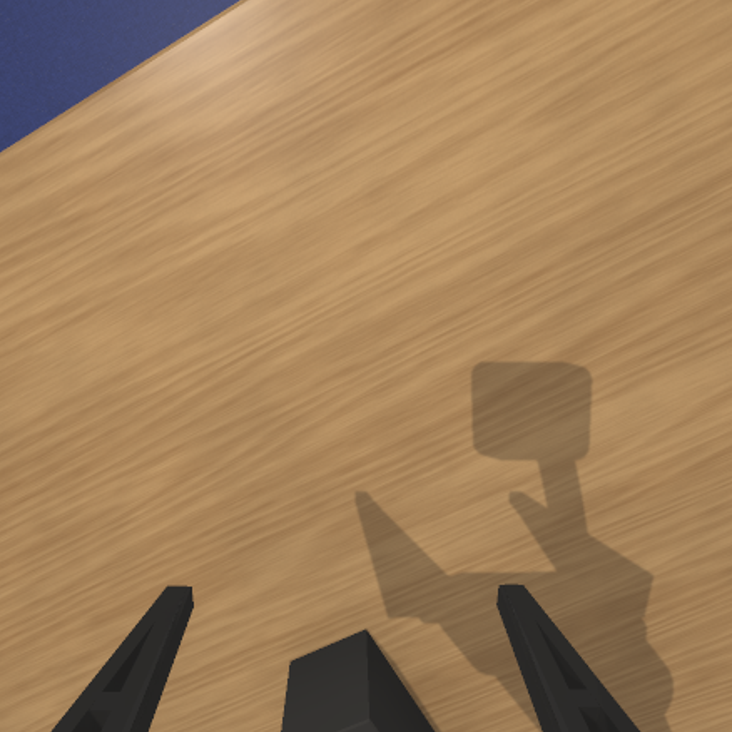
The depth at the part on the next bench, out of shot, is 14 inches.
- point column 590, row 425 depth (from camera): 9.1 inches.
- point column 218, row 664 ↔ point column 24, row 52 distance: 47.7 inches.
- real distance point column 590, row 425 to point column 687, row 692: 6.8 inches.
